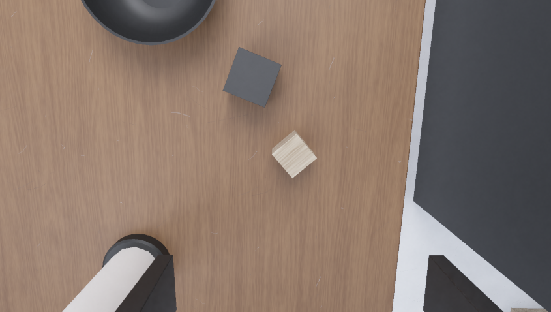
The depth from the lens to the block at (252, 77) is 39.2 centimetres.
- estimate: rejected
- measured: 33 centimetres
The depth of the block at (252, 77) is 33 centimetres.
